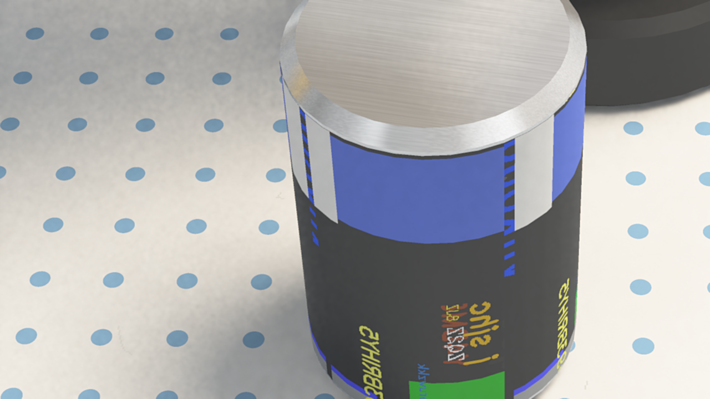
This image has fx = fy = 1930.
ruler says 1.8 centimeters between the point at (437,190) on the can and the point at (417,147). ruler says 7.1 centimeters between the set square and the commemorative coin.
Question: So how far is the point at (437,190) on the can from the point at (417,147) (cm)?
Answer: 1.8 centimeters

